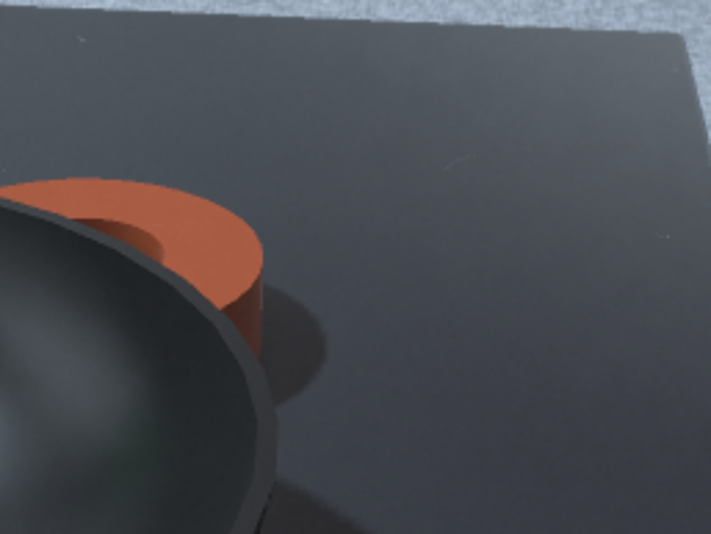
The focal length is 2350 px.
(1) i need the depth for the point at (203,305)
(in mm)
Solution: 367
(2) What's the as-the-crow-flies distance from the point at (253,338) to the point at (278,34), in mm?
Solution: 180
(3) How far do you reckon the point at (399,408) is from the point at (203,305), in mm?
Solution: 79
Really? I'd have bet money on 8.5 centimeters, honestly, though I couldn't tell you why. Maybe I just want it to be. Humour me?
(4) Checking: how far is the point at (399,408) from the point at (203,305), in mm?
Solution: 79
